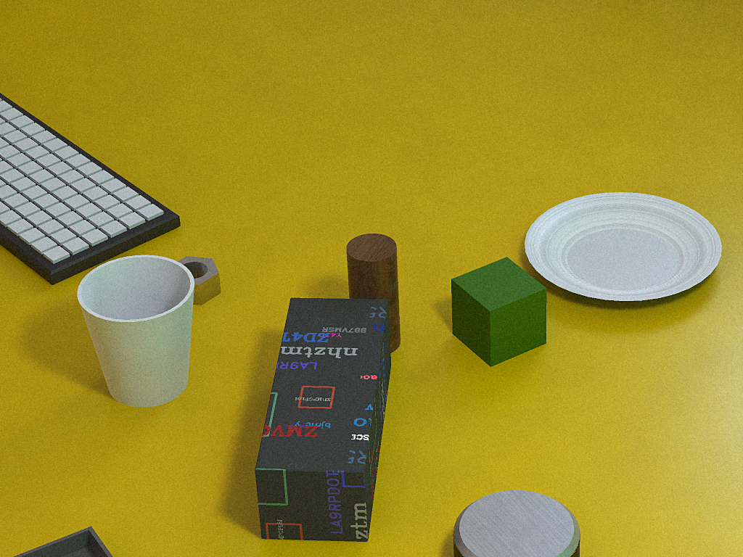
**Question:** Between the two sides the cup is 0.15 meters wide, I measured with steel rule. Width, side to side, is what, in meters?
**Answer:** 0.15 meters

